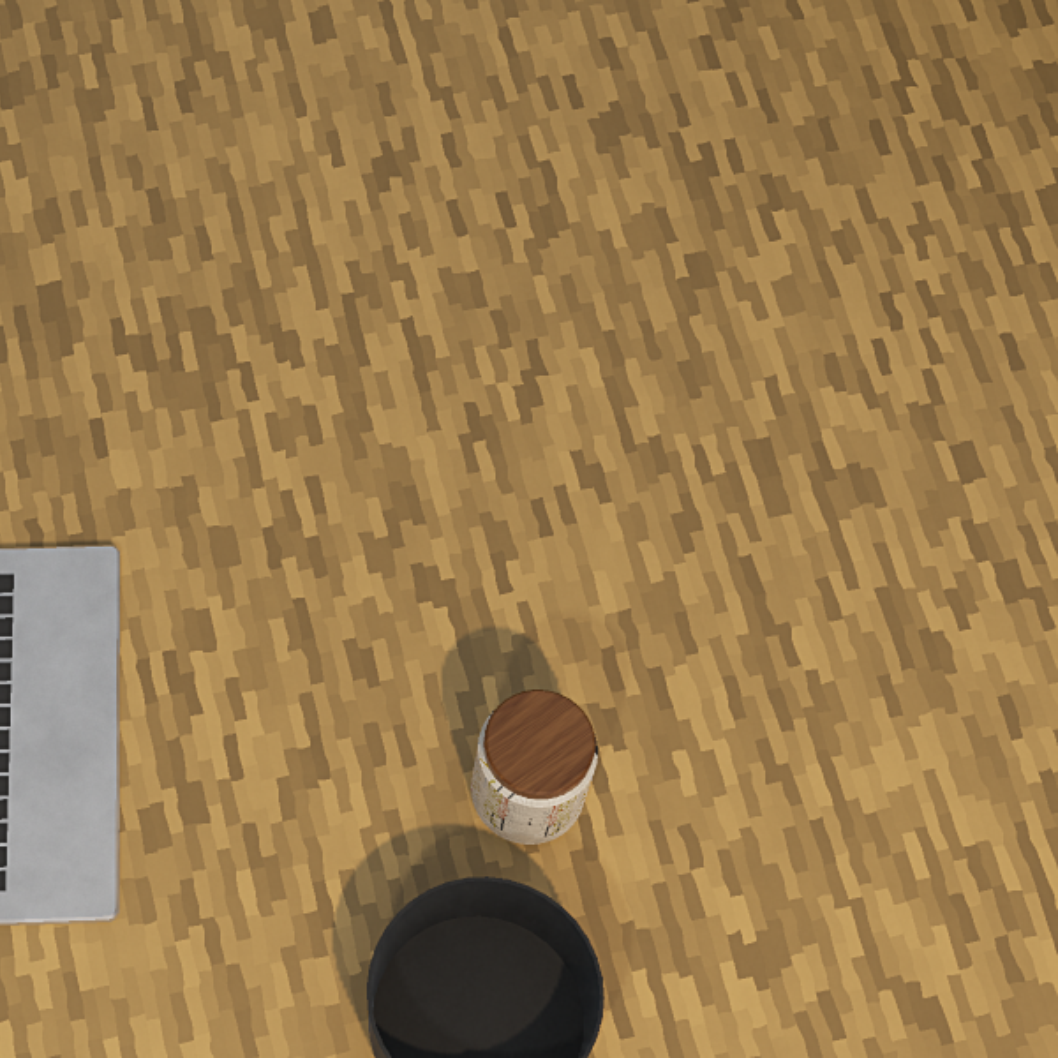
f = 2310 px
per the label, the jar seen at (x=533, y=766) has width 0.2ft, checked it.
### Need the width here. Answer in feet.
0.2ft.

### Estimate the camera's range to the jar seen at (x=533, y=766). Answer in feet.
~4ft.

